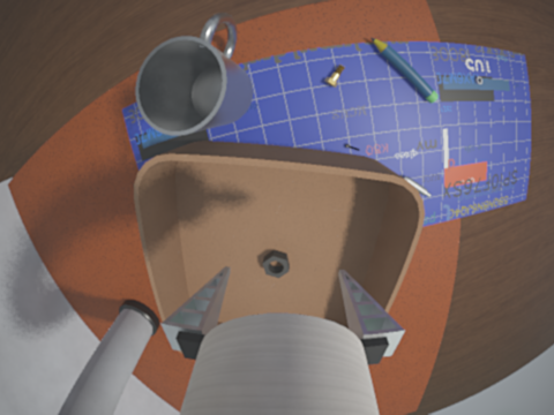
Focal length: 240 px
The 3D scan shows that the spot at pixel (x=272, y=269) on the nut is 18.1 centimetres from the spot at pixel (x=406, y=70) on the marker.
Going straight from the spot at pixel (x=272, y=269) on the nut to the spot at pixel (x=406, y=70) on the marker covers 18.1 centimetres.
